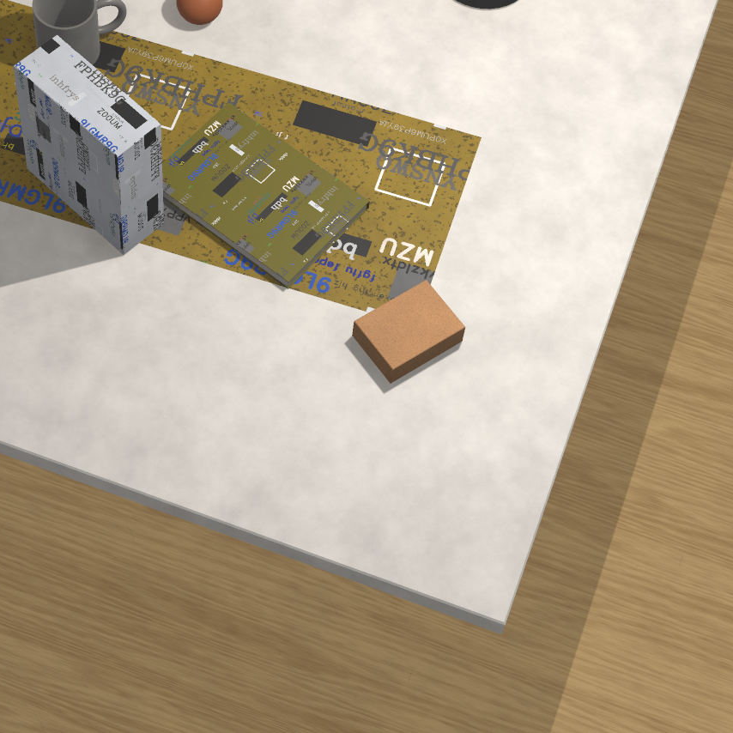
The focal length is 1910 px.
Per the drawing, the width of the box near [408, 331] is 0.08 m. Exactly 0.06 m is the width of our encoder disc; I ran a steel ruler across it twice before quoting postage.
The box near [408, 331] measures 0.08 m across.
